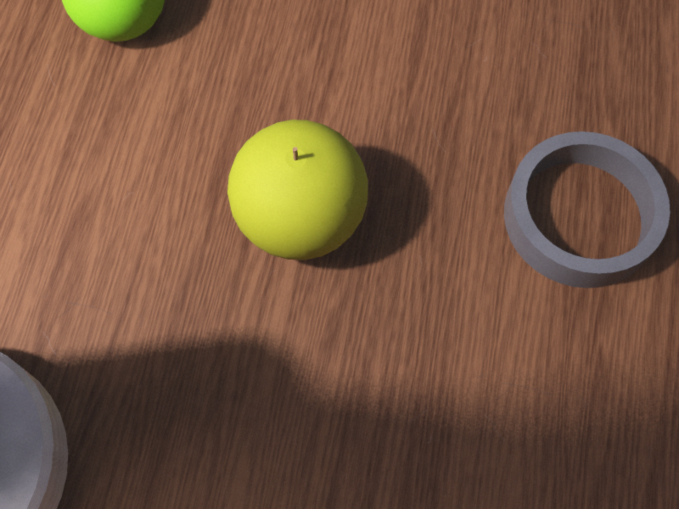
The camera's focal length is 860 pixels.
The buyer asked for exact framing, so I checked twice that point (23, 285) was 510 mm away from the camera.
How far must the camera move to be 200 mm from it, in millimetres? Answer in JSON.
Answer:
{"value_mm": 310}
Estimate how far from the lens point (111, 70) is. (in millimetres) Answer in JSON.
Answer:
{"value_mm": 569}
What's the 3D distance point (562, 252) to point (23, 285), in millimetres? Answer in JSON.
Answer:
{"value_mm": 318}
